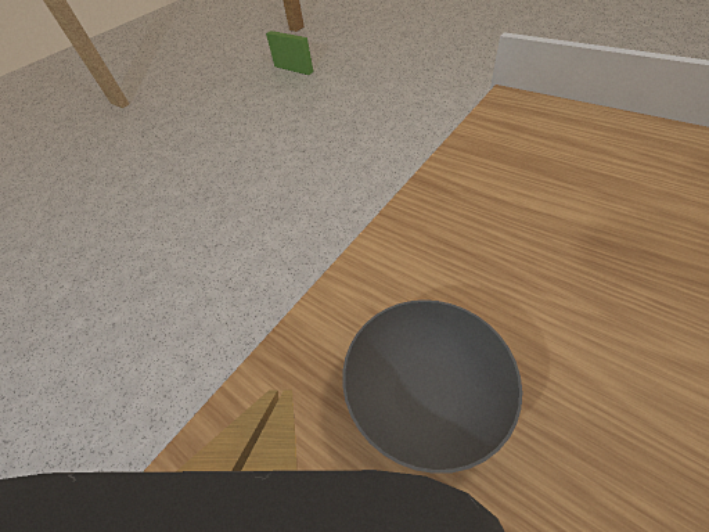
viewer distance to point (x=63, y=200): 76.5 inches
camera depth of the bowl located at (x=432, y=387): 17 inches
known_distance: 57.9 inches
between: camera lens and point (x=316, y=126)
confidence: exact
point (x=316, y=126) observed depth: 57.9 inches
